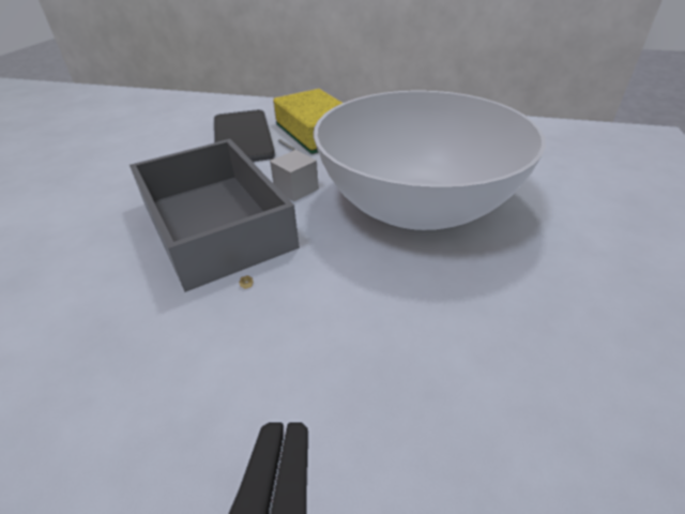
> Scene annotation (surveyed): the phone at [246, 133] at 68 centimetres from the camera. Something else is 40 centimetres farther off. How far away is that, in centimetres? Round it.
108 centimetres
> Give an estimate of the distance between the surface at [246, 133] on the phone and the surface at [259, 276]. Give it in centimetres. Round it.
34 centimetres
